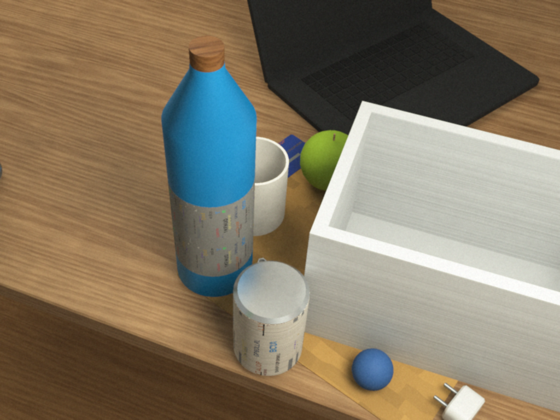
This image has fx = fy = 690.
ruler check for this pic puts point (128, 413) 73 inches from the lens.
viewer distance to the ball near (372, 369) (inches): 36.6
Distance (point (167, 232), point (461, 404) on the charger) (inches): 20.7
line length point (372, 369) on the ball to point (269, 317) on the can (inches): 6.7
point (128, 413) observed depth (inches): 73
